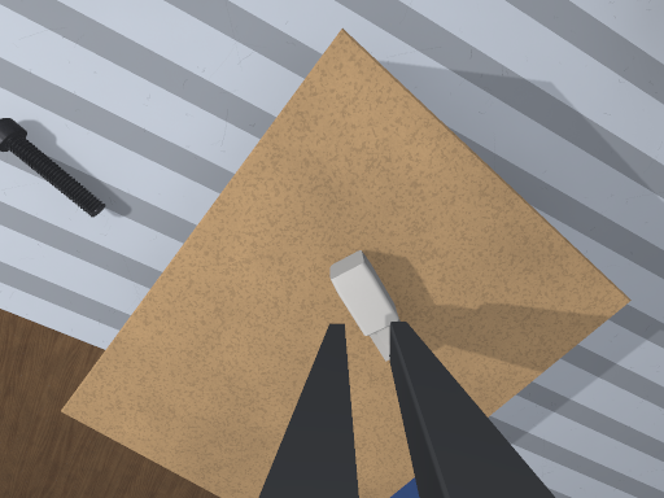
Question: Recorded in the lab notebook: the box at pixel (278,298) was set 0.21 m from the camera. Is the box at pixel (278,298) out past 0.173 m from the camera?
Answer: Yes

